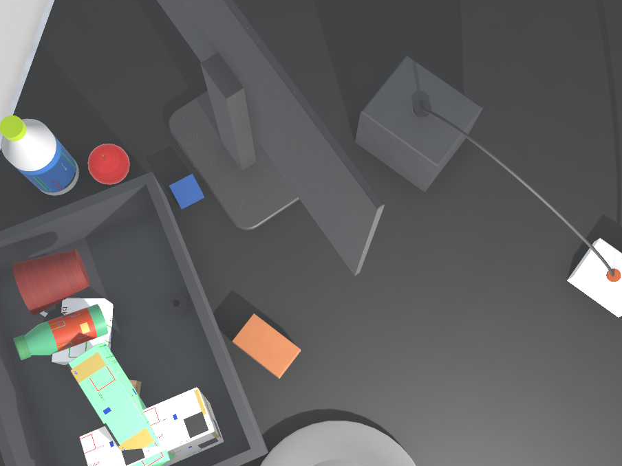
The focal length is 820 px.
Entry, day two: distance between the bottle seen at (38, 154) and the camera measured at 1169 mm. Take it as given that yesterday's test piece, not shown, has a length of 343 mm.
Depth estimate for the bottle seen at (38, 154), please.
1169 mm

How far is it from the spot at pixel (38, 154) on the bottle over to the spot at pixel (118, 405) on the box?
373 mm

